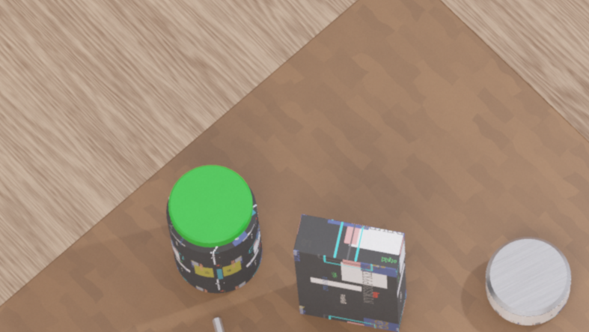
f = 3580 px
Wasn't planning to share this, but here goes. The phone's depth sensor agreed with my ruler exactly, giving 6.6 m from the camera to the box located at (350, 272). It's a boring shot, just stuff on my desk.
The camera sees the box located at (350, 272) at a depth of 6.6 m.
